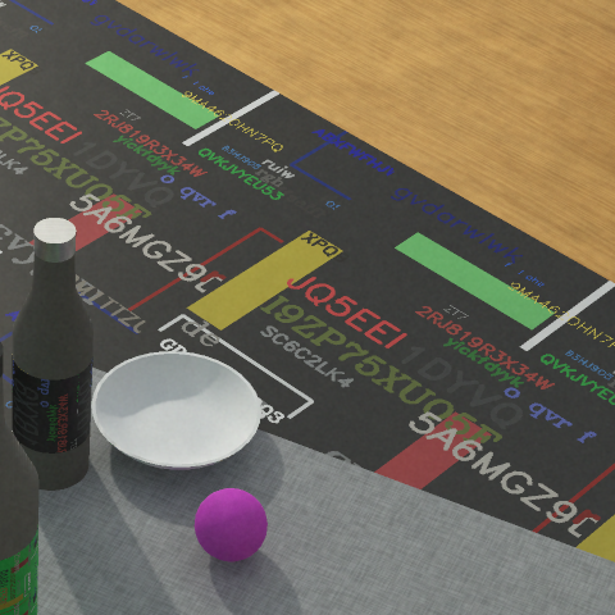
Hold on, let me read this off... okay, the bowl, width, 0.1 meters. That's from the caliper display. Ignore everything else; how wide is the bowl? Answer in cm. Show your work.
Physical span = 10.0 cm, as given
There's nothing to calculate: the width is 10.0 cm.
